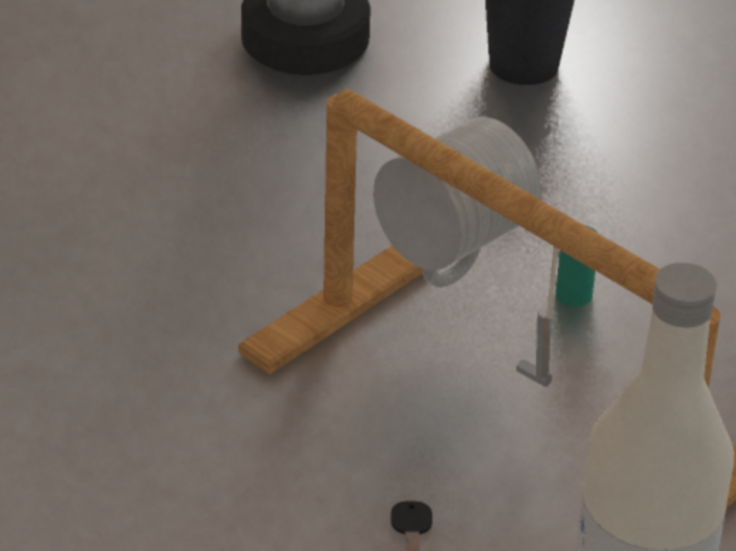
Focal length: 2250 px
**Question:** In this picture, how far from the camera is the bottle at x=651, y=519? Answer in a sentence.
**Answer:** The bottle at x=651, y=519 sits about 1172 millimetres away.

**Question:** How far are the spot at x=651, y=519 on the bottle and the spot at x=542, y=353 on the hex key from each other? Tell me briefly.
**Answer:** Just about 248 millimetres.

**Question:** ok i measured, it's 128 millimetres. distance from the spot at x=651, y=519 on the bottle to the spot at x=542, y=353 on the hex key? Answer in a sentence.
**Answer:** No need to estimate: it's 128 millimetres.

